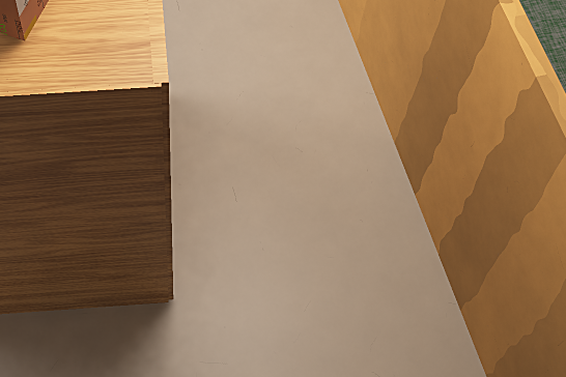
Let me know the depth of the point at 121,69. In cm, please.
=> about 88.5 centimeters
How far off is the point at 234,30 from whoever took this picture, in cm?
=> about 154.2 centimeters
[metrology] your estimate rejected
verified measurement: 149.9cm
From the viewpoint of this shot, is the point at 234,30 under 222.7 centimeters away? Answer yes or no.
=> yes
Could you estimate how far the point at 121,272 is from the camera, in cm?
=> about 119.9 centimeters
